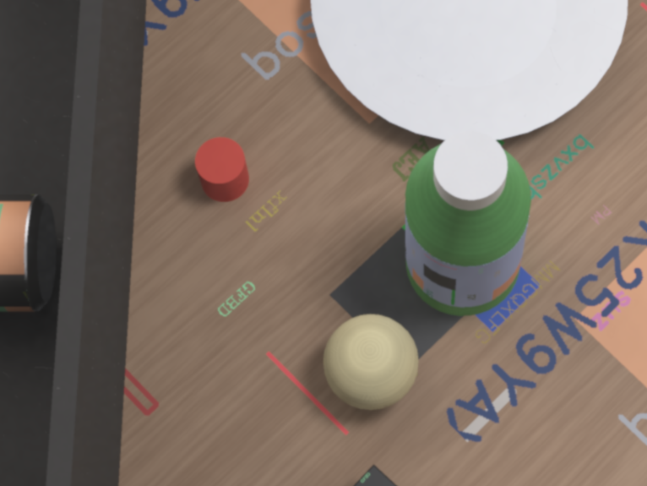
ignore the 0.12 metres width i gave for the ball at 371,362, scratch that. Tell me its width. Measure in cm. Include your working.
Depth ≈ 84.9 cm
Endpoints: (323, 362), (417, 362)
Size in pixels = 417 - 323 = 94 px
Focal length ≈ 1910 px
Real size = depth * size in pixels / focal length = 84.9 * 94 / 1910 = 4.2 cm
